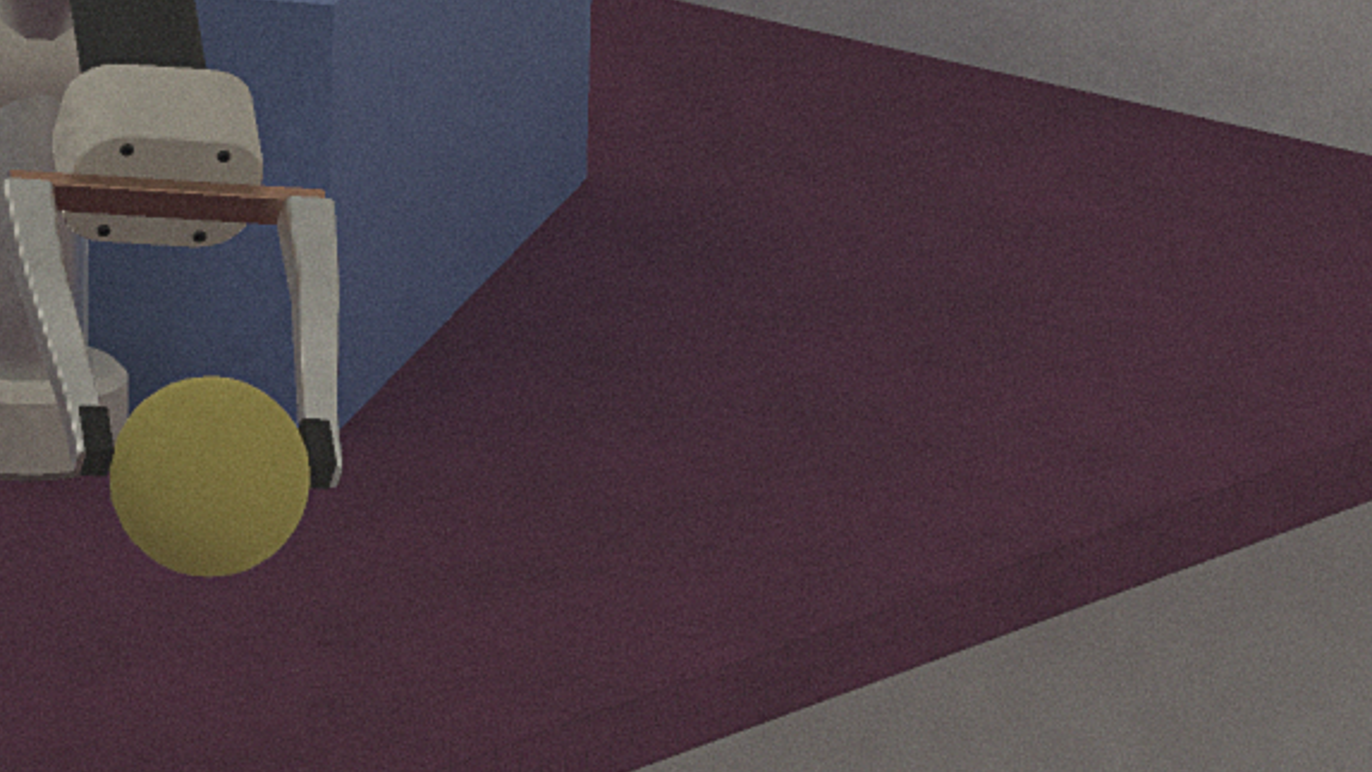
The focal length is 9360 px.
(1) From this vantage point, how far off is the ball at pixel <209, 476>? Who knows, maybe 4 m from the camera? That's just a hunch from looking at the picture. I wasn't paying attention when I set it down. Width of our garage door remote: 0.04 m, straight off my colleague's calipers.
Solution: It's about 3.08 m away.
